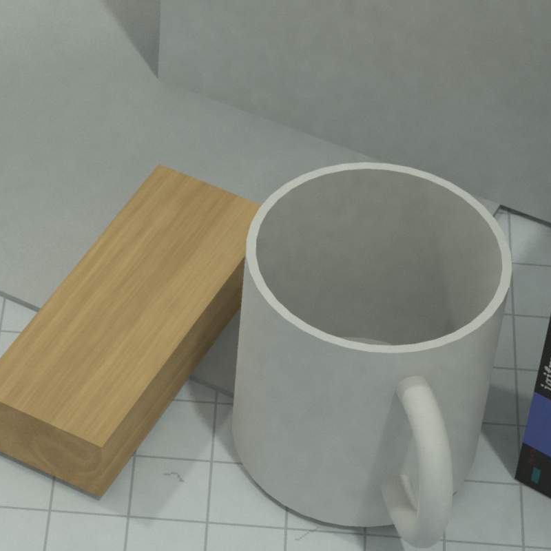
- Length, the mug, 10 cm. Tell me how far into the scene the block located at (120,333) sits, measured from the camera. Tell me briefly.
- The camera sees the block located at (120,333) at a depth of 66.3 cm.
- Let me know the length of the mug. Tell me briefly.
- The span of the mug along its longest direction is 10 cm.
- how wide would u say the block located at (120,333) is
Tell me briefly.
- The width across the block located at (120,333) works out to 4.6 cm.
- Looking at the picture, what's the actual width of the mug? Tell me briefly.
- The span of the mug from edge to edge is 6.8 cm.
